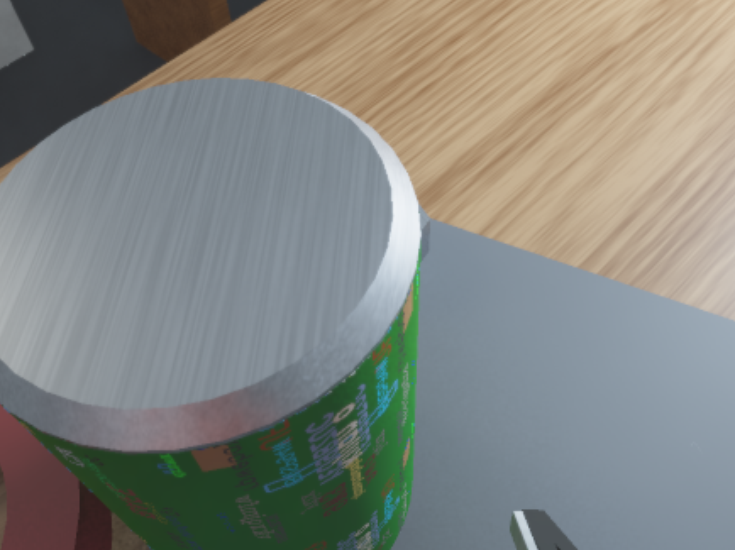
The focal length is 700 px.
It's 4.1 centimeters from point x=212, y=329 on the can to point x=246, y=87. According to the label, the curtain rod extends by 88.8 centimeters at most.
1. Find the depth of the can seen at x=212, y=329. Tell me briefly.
7.5 centimeters.
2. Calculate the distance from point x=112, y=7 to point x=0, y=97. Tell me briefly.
Straight line: 36.4 centimeters.
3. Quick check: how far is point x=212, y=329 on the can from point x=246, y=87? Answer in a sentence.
I get 4.1 centimeters.
